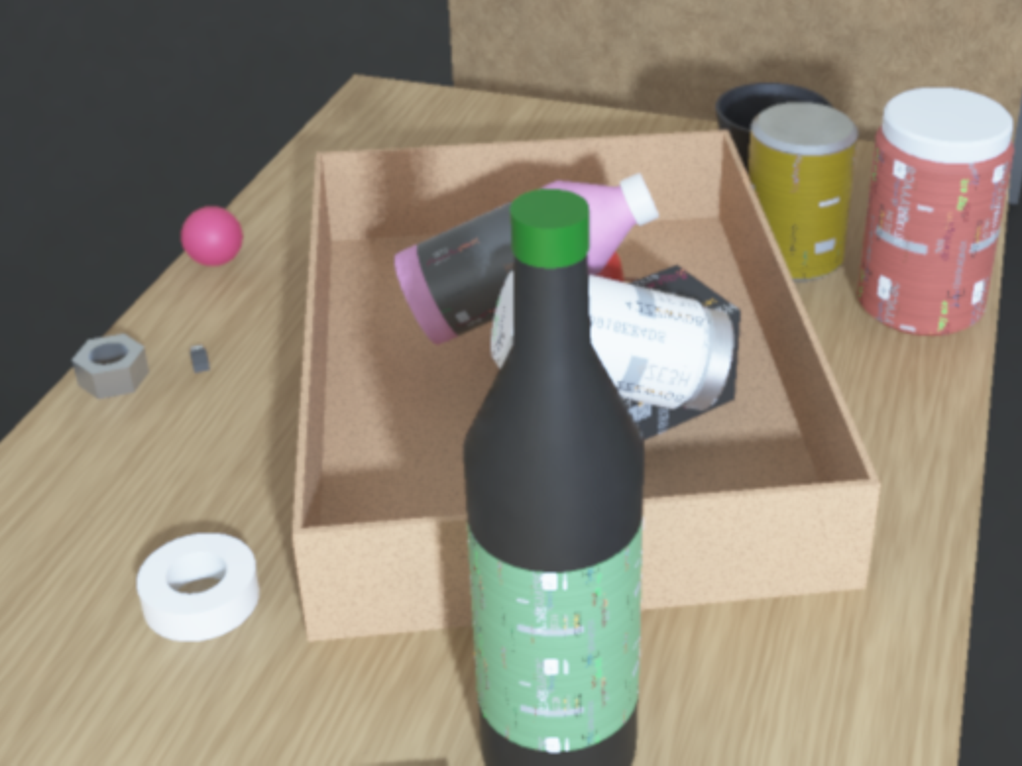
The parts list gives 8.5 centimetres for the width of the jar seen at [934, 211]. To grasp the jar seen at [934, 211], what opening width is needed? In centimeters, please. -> 8.5 centimetres
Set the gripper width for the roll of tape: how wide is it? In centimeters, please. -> 5.9 centimetres
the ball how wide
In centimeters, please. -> 4.1 centimetres
